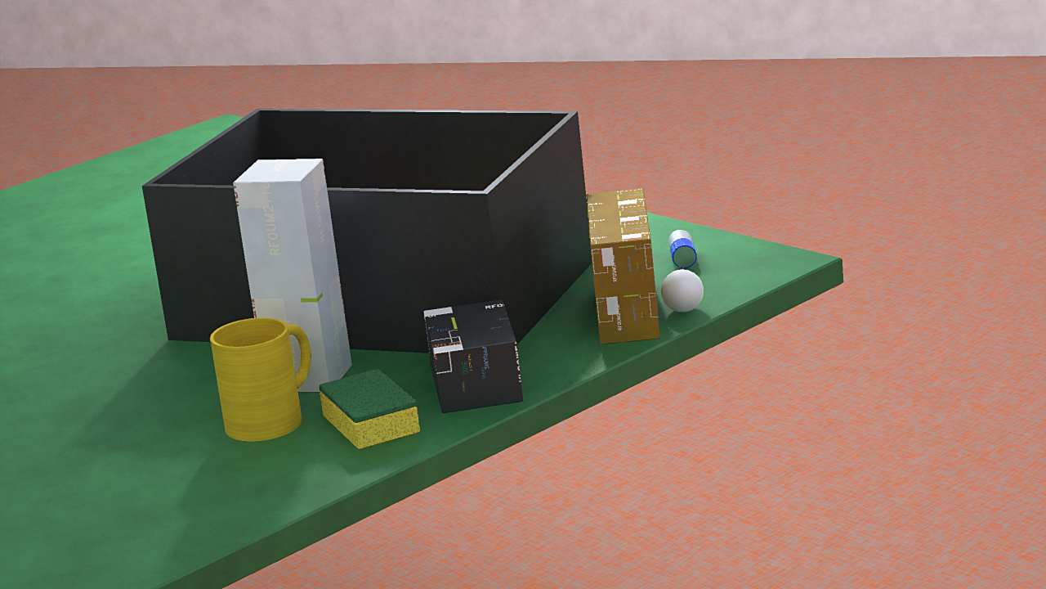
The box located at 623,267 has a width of 6 cm.
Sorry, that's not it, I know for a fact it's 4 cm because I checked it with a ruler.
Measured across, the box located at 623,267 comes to 4 cm.
